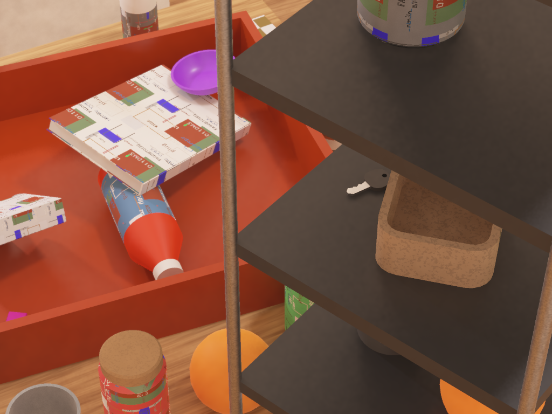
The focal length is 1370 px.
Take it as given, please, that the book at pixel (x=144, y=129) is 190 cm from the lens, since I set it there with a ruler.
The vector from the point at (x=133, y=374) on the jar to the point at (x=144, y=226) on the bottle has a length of 35 cm.
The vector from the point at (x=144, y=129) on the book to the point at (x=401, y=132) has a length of 88 cm.
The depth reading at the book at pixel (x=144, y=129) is 190 cm.
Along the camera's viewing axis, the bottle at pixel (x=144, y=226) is 178 cm out.
